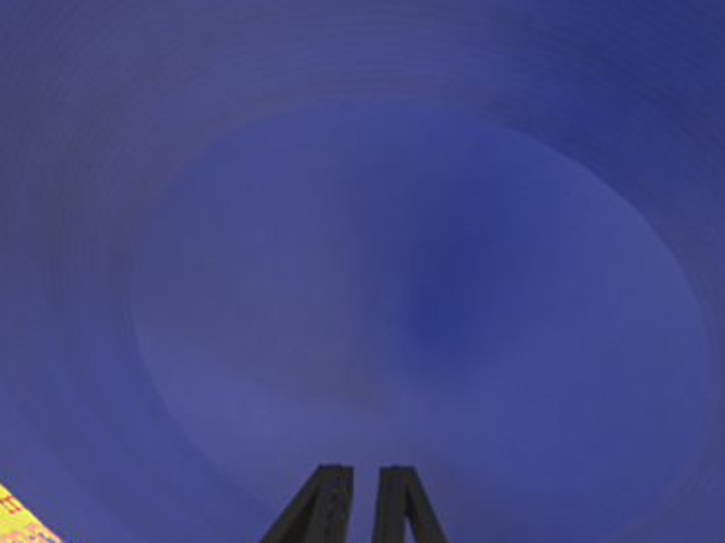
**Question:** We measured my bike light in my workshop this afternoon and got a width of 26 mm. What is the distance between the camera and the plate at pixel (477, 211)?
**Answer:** 92 mm.

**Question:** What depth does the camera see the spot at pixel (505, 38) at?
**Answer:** 73 mm.

